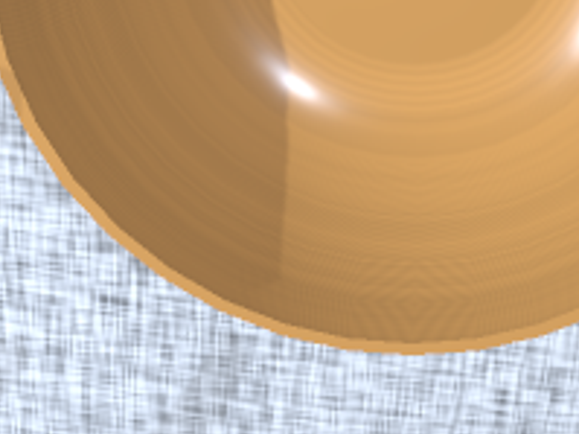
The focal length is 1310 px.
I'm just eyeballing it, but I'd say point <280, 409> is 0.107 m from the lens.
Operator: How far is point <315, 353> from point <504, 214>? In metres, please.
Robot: 0.077
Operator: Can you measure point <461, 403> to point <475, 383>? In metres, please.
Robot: 0.008
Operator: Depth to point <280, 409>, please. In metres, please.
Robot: 0.358
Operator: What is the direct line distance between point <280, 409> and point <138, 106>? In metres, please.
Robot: 0.106
